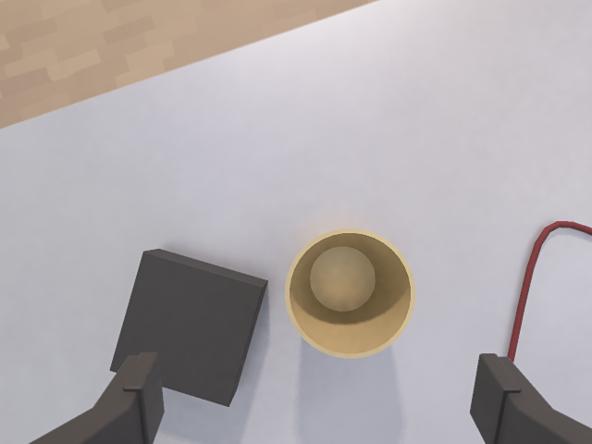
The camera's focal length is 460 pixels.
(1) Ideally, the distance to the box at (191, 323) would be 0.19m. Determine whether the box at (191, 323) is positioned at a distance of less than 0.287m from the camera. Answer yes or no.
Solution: no
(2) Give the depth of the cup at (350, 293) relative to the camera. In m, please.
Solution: 0.369m
